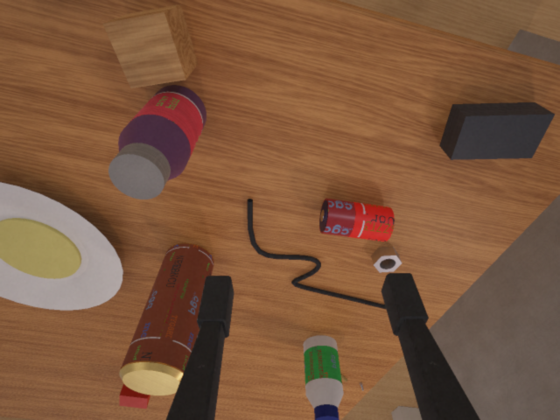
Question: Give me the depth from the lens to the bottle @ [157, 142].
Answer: 18.4 centimetres from the camera.

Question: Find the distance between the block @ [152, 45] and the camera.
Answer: About 19 centimetres.

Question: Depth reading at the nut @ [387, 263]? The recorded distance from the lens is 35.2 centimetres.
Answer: Based on your figure, 35.2 centimetres.

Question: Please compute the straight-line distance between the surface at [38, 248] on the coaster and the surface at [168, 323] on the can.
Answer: Straight line: 18.7 centimetres.

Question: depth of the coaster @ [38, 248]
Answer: That's 33.9 centimetres.

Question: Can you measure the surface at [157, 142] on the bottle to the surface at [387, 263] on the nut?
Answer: 27 centimetres

